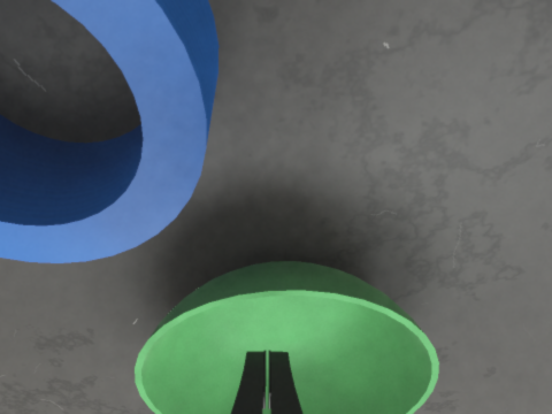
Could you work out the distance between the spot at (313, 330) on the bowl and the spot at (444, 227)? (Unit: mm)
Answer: 92 millimetres
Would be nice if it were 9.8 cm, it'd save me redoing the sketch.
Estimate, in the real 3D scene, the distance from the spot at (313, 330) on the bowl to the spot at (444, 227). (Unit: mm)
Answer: 92 millimetres
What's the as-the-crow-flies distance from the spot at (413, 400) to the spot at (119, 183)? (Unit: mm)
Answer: 175 millimetres
